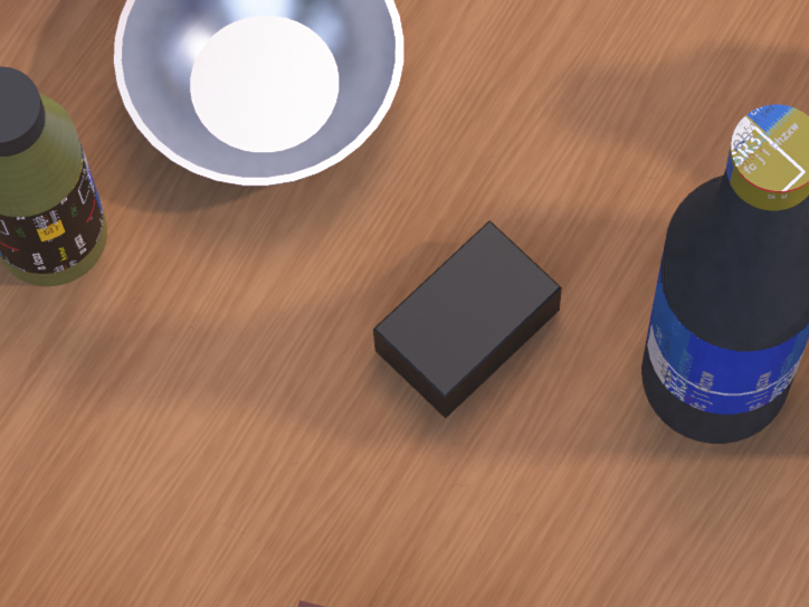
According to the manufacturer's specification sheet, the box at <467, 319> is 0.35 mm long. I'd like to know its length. I think there's been a mix-up: it looks like 69 mm, not 0.35 mm.
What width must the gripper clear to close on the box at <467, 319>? 44 mm.
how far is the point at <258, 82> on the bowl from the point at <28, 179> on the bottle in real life 148 mm.
